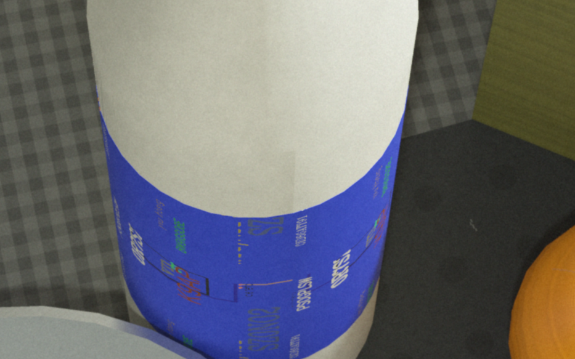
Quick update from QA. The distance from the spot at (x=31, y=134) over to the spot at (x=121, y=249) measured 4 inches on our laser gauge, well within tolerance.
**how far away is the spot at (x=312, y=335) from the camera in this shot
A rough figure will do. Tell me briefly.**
That's 25 inches.

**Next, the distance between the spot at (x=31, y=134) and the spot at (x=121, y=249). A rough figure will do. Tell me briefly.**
Straight line: 4 inches.

